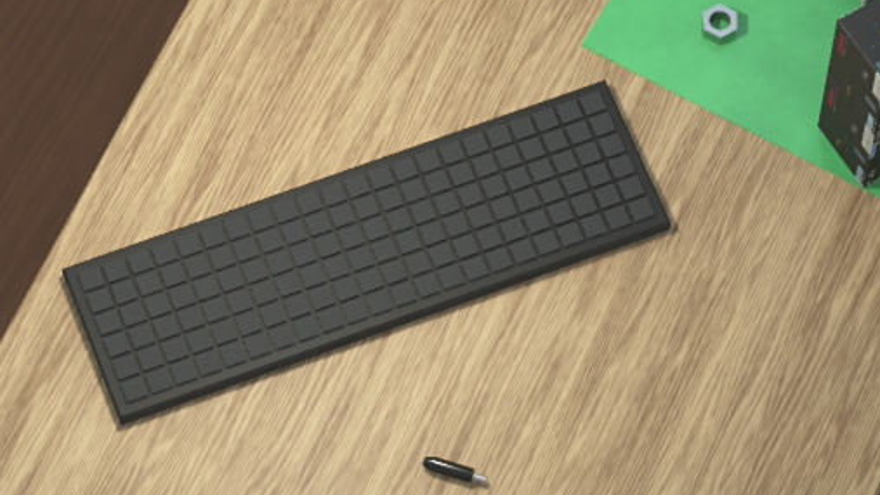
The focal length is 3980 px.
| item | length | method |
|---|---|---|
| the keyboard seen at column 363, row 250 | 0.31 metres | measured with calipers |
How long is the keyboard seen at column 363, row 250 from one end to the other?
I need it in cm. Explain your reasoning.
Physical size ≈ 31.0 cm (as stated)
There's nothing to calculate: the length is 31.0 cm.
